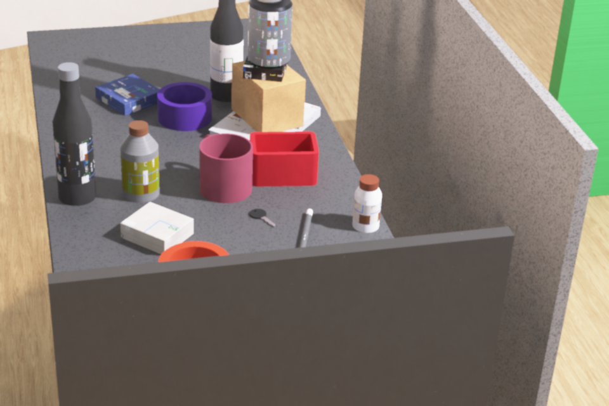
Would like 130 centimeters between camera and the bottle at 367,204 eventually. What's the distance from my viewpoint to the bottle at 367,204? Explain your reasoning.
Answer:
Physical span ≈ 9.3 cm
Opposite edges: (365, 232), (369, 175)
Apparent span = √((369 - 365)² + (232 - 175)²) = 57 px
Focal length ≈ 1200 px
Depth = focal length × physical span / apparent span = 1200 × 9.3 / 57 = 195.8 cm
